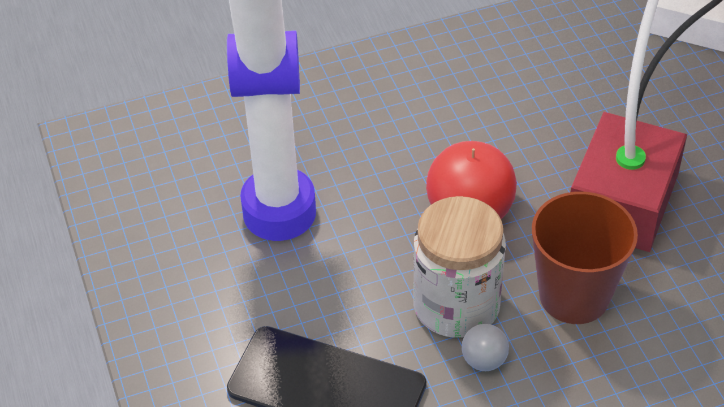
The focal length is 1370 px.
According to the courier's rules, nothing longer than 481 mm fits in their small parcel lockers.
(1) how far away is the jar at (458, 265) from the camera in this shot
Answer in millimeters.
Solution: It's about 1112 mm away.
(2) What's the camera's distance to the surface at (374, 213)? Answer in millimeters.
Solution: That's 1285 mm.
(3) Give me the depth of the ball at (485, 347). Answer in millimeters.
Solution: 1138 mm.
